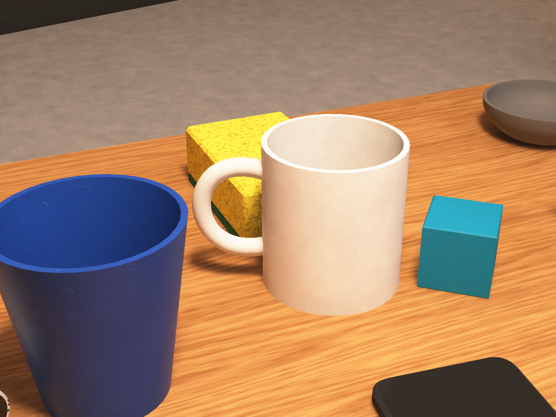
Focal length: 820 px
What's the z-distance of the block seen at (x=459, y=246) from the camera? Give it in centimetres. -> 42.3
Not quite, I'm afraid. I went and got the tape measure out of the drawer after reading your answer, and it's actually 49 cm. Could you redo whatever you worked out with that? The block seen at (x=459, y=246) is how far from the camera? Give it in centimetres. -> 49
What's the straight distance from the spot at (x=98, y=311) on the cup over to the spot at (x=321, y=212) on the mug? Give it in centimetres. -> 14.7
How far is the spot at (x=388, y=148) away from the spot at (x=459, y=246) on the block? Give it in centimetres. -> 7.4
